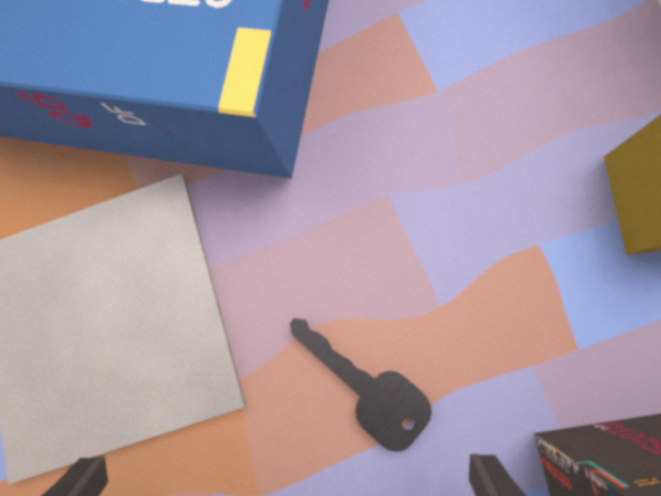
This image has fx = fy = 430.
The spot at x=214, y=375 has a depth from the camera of 137 millimeters.
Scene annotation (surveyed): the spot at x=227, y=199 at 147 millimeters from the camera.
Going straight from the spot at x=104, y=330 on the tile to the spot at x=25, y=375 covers 30 millimeters.
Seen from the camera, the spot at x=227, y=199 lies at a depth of 147 millimeters.
